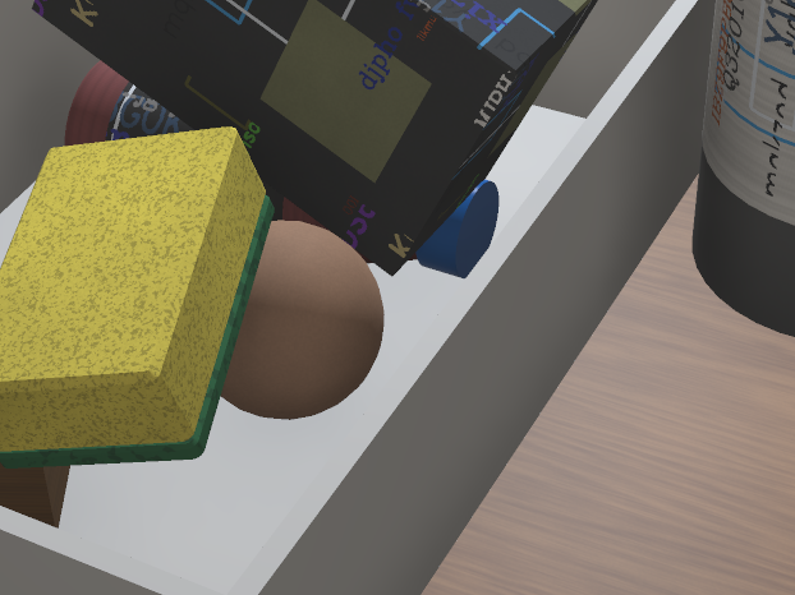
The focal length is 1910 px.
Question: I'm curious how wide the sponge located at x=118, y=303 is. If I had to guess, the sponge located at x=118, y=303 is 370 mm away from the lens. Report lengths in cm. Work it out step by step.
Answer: Distance from the camera ≈ 48.8 cm
Edges: (3, 264), (237, 332)
Apparent span = sqrt((237 - 3)^2 + (332 - 264)^2) = 244 px
Real span = distance from the camera * apparent span / focal length = 48.8 * 244 / 1910 = 6.2 cm
